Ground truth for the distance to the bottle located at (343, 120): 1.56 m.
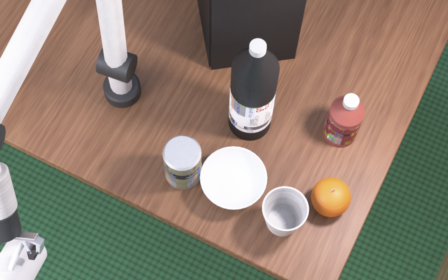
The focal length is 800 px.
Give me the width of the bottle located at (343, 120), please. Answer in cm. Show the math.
Distance ≈ 156.0 cm (as stated)
Edge pixels: (328, 113), (359, 126)
Size in the image = √((359 − 328)² + (126 − 113)²) = 34 px
True size = distance × size in the image ÷ focal length = 156.0 × 34 ÷ 800 = 6.6 cm
